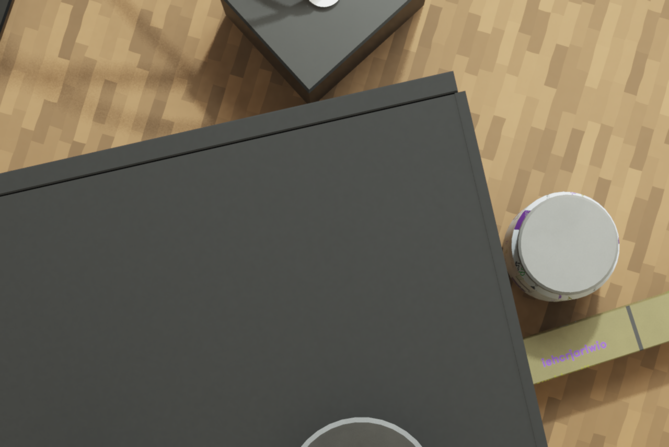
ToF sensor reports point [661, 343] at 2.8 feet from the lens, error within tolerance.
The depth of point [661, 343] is 2.8 feet.
